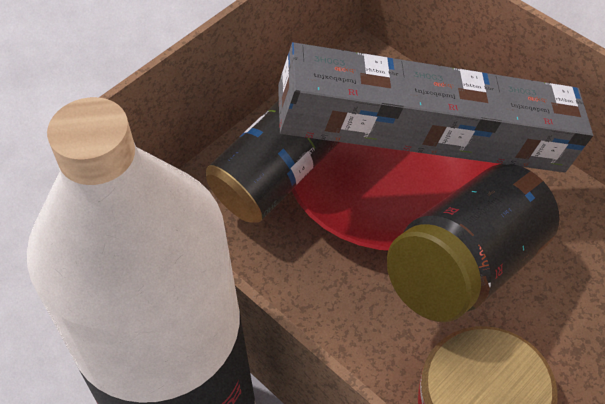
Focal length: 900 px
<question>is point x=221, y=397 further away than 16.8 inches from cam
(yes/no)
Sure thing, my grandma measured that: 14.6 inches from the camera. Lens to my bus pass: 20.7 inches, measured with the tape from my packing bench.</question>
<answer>no</answer>
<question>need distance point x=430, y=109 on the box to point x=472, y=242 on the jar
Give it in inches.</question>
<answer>2.7 inches</answer>
